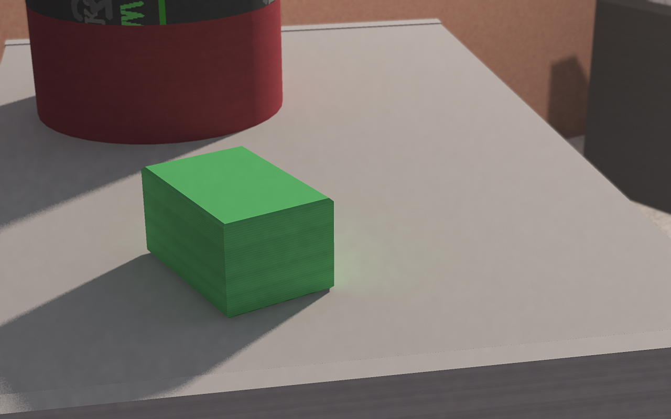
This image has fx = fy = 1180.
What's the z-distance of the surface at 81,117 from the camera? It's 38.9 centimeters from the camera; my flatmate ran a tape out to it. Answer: 38.9 centimeters
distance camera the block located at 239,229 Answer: 26.9 centimeters
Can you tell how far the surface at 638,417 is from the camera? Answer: 26.8 centimeters
